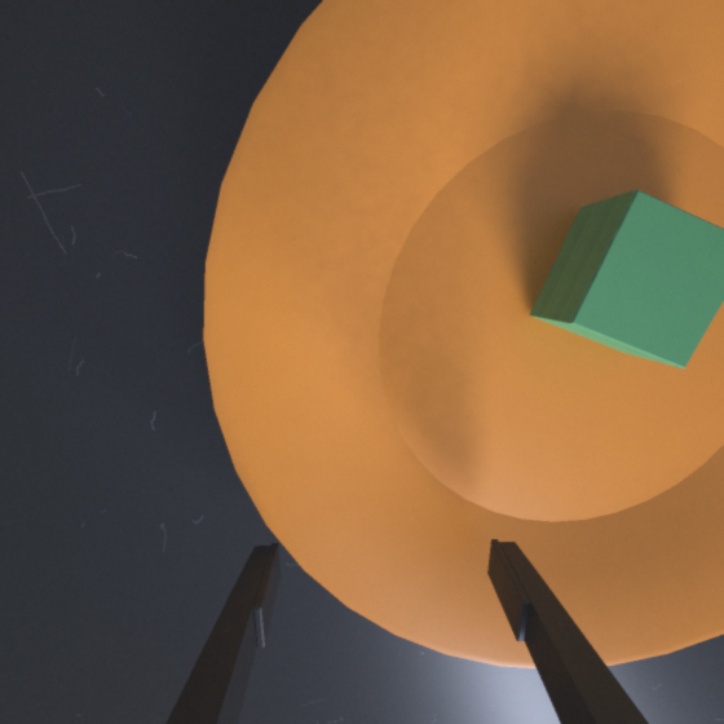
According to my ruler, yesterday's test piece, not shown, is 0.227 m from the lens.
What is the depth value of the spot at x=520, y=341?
0.125 m
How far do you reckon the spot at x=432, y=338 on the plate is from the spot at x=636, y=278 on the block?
0.058 m
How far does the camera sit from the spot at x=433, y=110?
0.104 m
